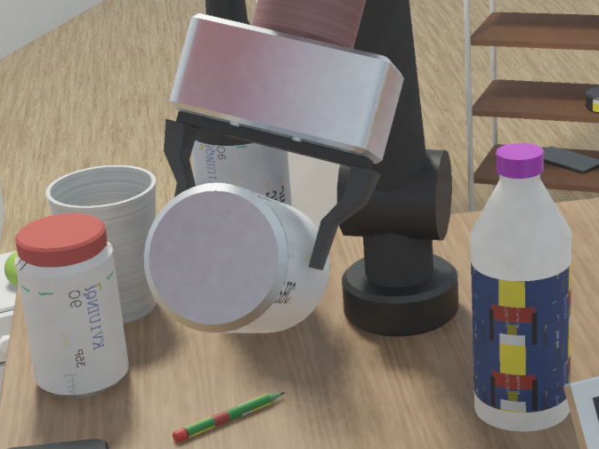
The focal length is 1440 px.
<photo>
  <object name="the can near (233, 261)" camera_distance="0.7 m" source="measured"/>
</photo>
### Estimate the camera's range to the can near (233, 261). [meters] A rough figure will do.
According to the information above, 0.7 m.

